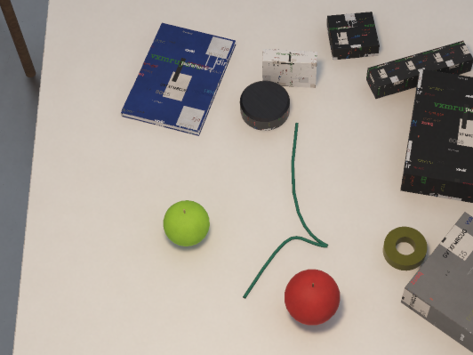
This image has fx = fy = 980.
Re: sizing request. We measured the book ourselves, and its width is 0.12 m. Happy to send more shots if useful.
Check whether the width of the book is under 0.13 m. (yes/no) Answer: yes
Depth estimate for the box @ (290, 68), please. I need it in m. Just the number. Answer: 1.42
